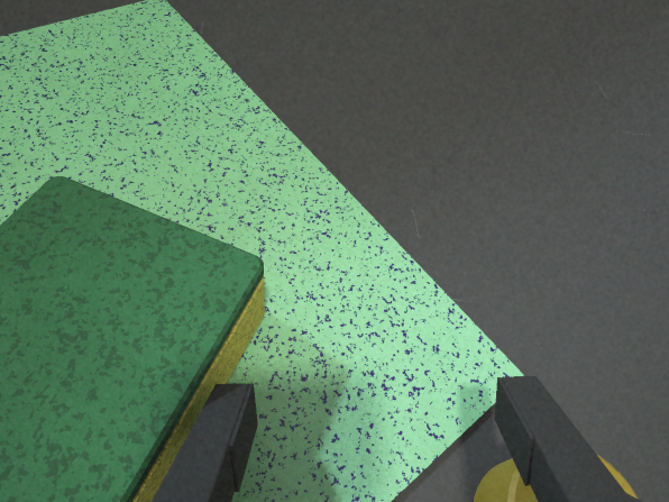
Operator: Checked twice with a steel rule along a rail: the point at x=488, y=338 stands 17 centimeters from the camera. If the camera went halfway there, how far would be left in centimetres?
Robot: 8.5
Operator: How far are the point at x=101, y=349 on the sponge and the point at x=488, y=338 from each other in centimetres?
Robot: 12.5
